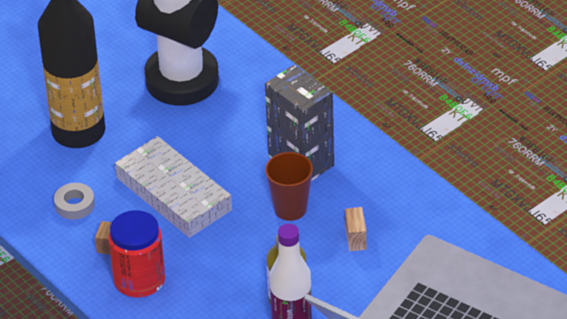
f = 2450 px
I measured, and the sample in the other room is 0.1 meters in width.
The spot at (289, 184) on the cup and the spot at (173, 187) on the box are 0.2 meters apart.
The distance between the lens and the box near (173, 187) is 3.9 meters.
